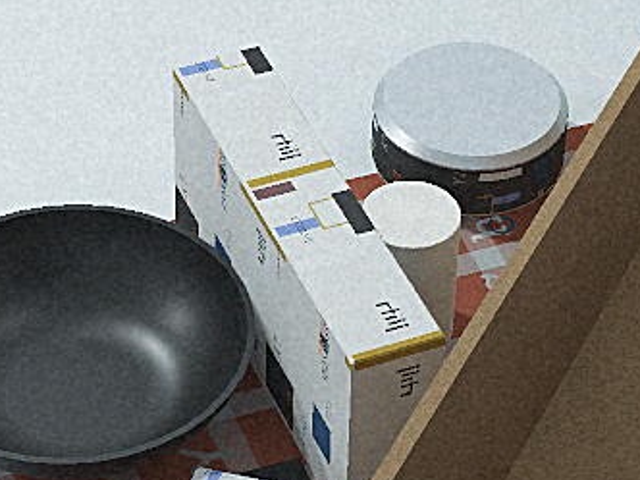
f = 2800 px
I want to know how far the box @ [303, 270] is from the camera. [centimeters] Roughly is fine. 105
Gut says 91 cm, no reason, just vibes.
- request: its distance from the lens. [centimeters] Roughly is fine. 105
